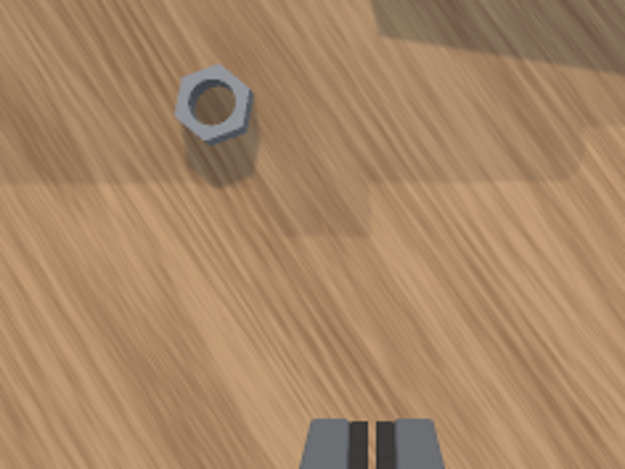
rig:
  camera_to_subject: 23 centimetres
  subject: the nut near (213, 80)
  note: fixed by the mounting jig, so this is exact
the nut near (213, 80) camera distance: 23 centimetres
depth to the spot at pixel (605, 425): 23 centimetres
